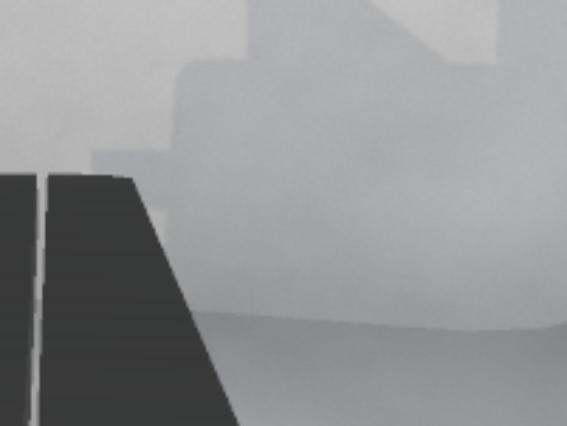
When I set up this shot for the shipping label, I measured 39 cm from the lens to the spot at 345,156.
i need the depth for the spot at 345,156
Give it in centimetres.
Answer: 39 cm
